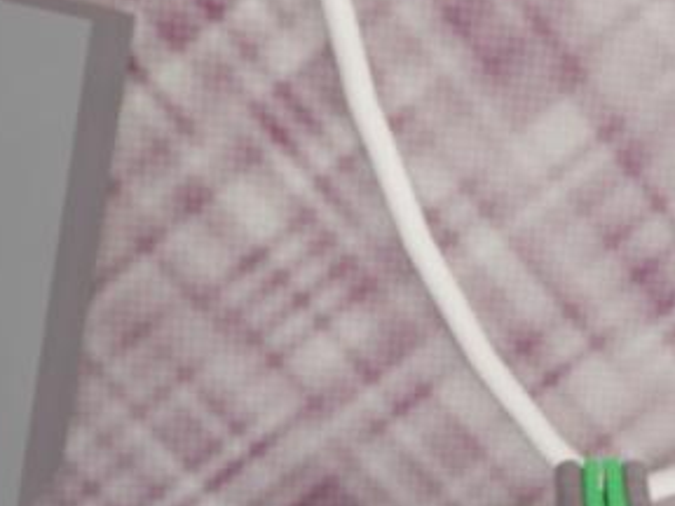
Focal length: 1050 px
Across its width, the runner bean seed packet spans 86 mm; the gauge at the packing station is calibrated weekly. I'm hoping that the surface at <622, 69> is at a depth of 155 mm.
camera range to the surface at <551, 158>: 189 mm.
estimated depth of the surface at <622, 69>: 184 mm.
